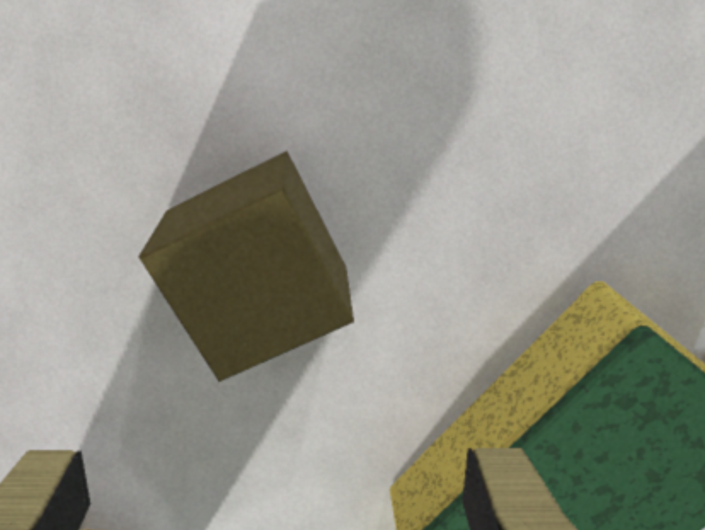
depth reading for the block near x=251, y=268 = 0.172 metres.
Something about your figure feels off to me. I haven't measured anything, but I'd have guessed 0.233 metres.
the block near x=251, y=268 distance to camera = 0.172 metres.
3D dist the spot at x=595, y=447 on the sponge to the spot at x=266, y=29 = 0.149 metres.
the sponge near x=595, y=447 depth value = 0.201 metres.
